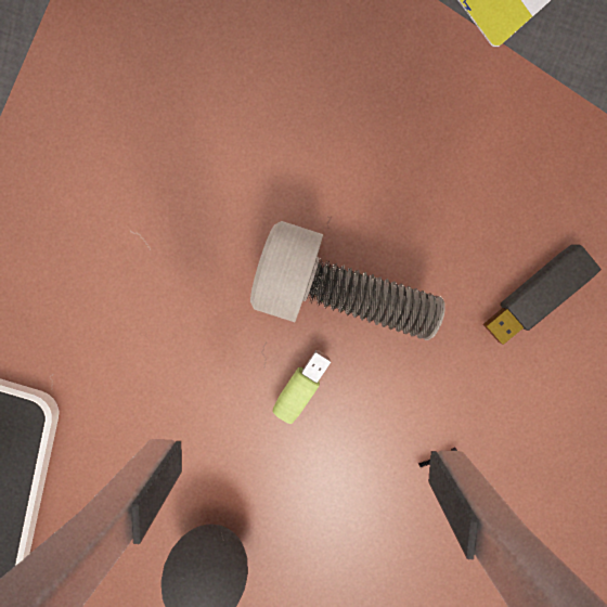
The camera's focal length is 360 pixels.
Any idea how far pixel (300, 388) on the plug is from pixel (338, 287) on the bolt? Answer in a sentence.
My estimate is 5.3 cm.
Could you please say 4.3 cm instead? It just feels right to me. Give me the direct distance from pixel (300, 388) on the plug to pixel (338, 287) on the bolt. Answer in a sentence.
It comes to 5.3 cm.
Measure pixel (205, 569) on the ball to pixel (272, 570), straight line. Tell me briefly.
5.3 cm
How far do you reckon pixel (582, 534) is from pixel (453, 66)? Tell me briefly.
23.7 cm
